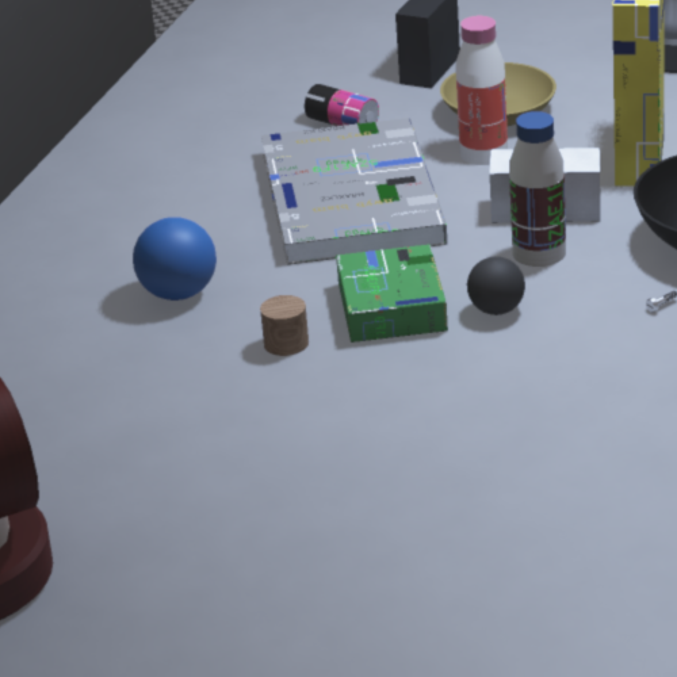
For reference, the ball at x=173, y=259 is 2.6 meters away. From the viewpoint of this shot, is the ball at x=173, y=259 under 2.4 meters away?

No

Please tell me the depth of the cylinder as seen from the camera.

2.5 meters

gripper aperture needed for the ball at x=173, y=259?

0.1 meters

